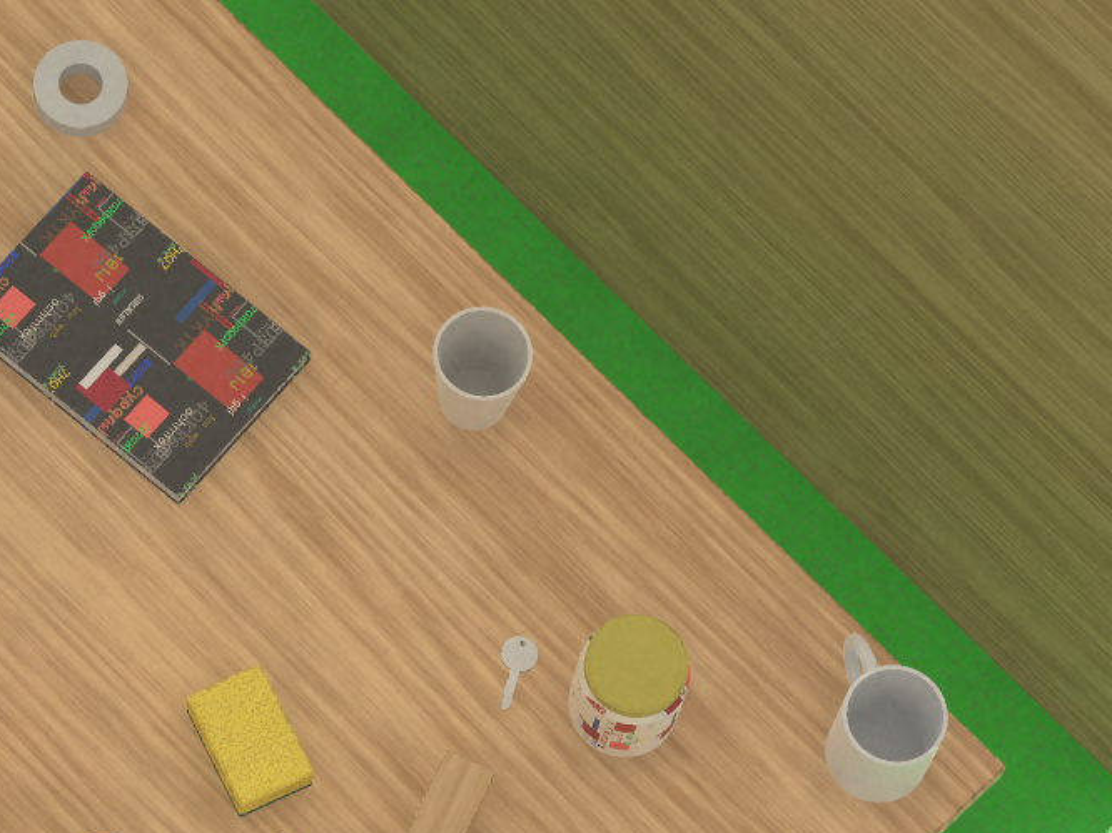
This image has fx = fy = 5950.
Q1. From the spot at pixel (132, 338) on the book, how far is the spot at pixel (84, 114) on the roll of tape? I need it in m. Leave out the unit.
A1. 0.17

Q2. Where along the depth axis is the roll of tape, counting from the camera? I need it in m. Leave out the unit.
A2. 4.25

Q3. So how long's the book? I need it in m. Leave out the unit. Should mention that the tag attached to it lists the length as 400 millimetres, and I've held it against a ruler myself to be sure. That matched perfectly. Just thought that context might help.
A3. 0.4

